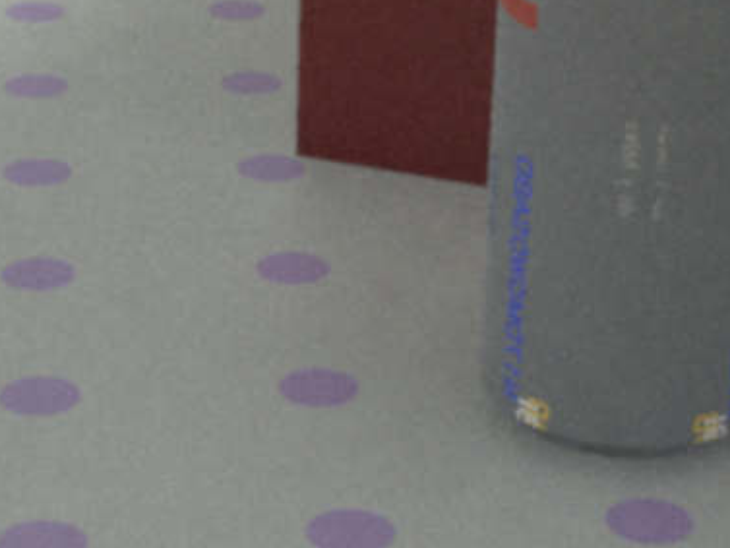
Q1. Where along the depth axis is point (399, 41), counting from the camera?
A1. about 0.632m

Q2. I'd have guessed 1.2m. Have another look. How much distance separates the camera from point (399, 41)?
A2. about 0.632m

